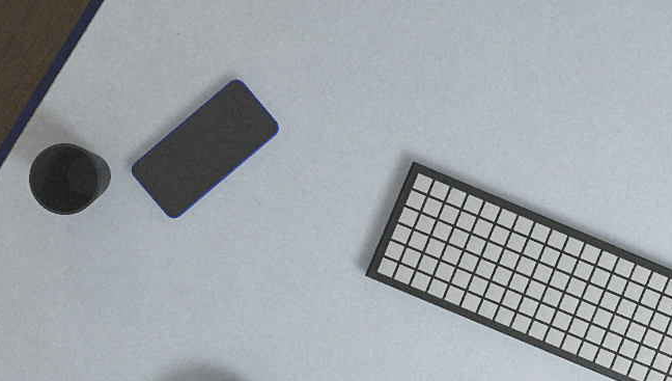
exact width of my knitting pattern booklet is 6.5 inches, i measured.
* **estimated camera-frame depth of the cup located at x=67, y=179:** 45.5 inches.
